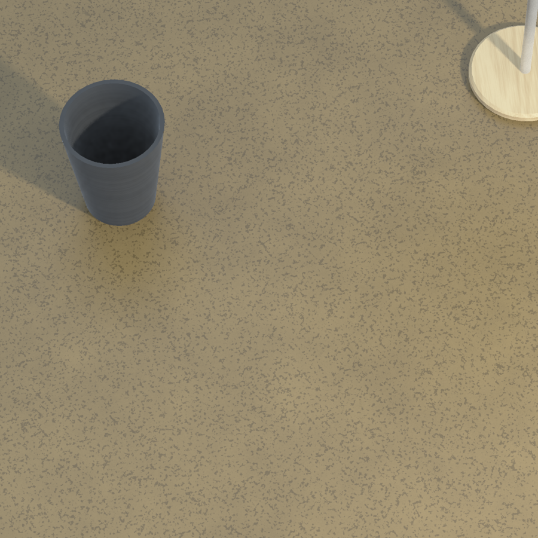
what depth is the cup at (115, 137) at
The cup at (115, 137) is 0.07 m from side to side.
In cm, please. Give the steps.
Actual size ≈ 7.0 cm (from the question)
Edge pixels: (72, 168), (163, 134)
Apparent size = √((163 − 72)² + (168 − 134)²) = 97 px
Focal length ≈ 2700 px
Depth = focal length × actual size / apparent size = 2700 × 7.0 / 97 = 194.8 cm
